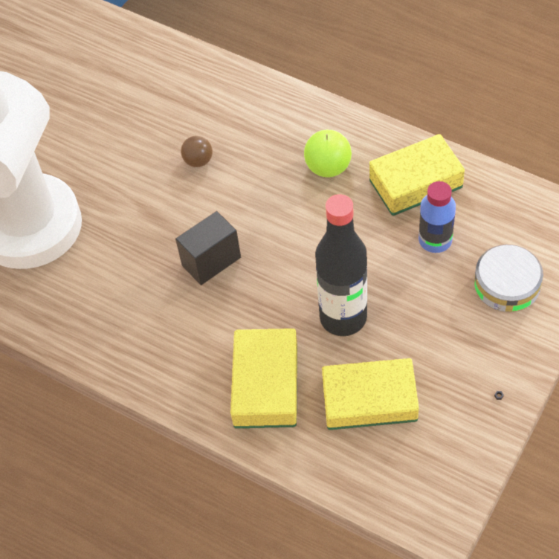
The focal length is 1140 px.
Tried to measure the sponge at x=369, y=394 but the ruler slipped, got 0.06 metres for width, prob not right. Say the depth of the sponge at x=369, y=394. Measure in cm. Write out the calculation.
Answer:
Actual size ≈ 7.6 cm
Opposite edges: (367, 362), (373, 425)
Size in pixels = √((373 − 367)² + (425 − 362)²) = 63 px
Distance = focal length × actual size ÷ size in pixels = 1140 × 7.6 ÷ 63 = 137.5 cm
